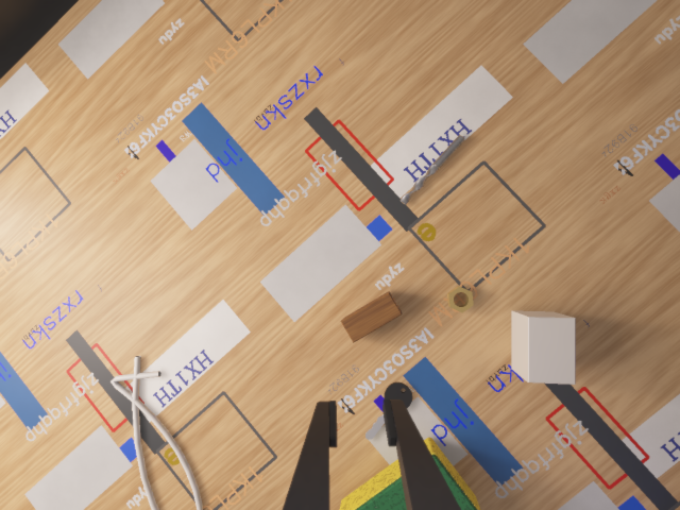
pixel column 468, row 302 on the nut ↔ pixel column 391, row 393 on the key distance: 4 in
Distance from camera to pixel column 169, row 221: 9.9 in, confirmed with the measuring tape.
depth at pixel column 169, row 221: 9.9 in
